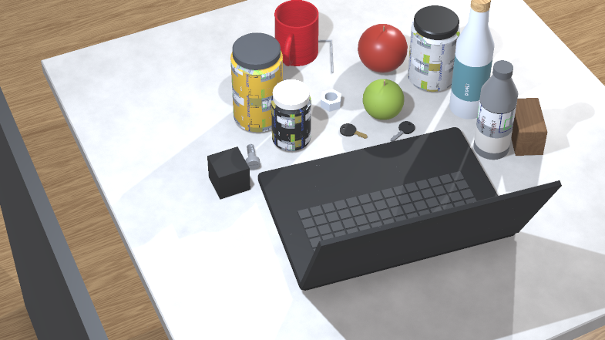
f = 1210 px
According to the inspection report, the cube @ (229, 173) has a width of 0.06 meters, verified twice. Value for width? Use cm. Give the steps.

Physical size ≈ 6.0 cm (given)
No estimate is needed, so the answer is 6.0 cm.
